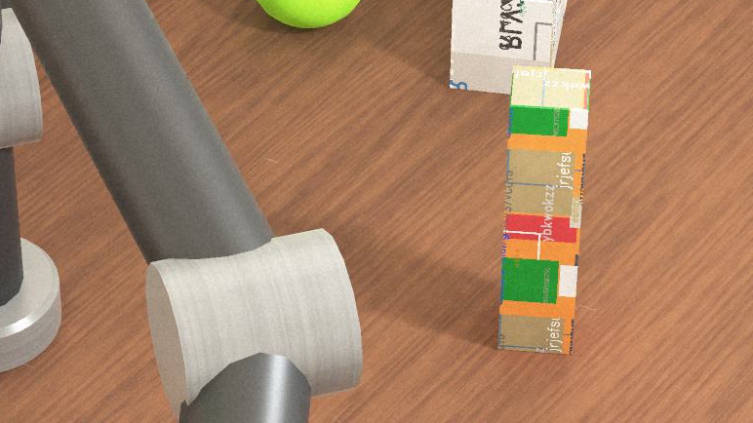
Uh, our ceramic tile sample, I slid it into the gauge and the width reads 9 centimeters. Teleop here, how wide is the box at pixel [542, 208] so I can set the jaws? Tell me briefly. The box at pixel [542, 208]: about 4 centimeters.
